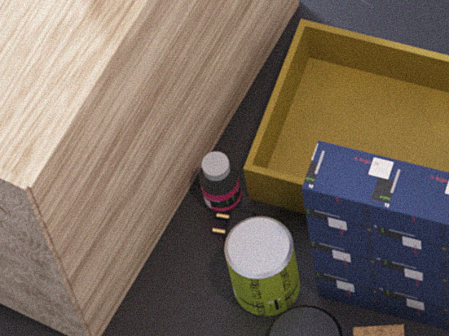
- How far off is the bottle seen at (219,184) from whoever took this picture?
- About 238 centimetres
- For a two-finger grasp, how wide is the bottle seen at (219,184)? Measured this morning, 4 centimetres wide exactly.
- 4 centimetres
